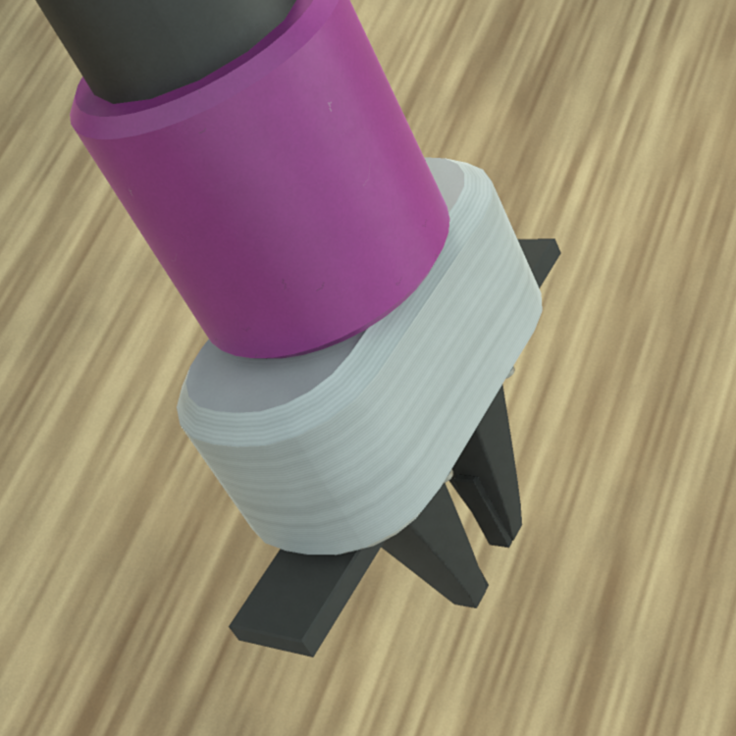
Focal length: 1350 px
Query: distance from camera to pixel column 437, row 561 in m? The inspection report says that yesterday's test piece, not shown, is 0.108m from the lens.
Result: 0.328m
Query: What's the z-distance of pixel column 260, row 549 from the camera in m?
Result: 0.449m
